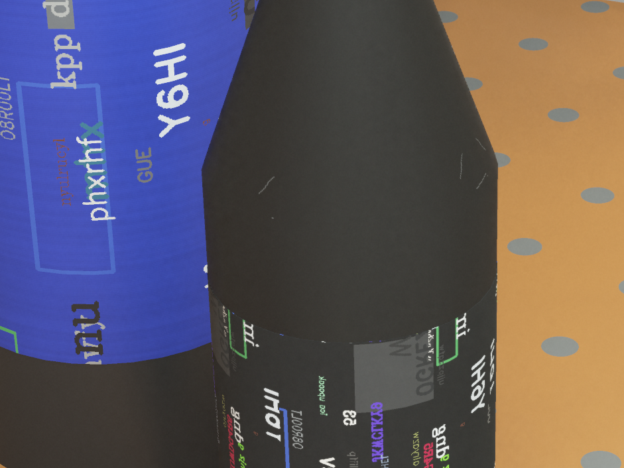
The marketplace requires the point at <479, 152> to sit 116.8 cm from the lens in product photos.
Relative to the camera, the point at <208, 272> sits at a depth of 46.8 cm.
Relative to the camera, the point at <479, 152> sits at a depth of 45 cm.
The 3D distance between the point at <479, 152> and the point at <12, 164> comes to 15.1 cm.
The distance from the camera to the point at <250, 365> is 46 cm.
